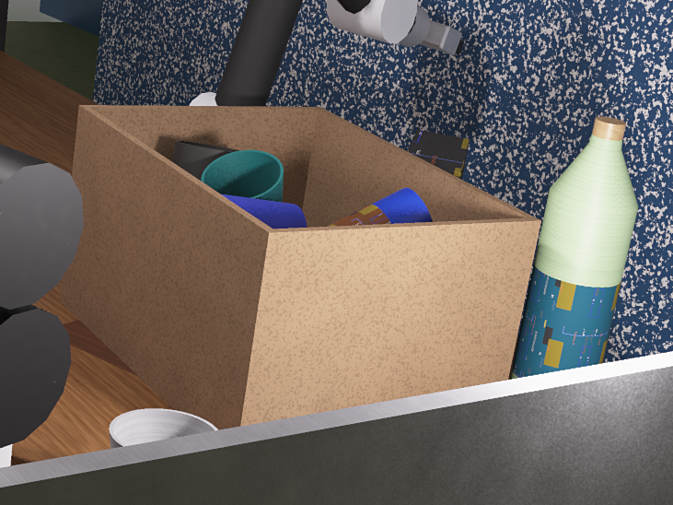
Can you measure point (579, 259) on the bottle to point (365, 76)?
887 mm
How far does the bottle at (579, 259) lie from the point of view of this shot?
1468 mm
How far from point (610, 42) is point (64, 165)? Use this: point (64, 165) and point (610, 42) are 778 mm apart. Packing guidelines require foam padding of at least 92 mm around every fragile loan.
778 mm
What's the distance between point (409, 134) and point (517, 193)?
237 mm
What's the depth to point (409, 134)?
2220 mm
